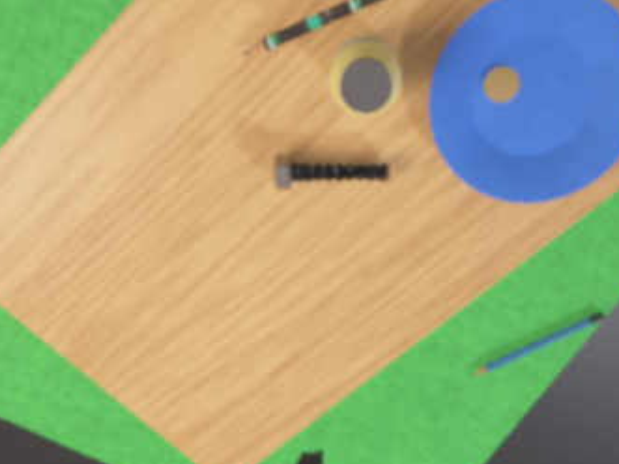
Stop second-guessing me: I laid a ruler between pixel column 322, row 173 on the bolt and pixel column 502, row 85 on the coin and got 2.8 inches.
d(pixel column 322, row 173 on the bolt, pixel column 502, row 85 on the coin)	2.8 inches
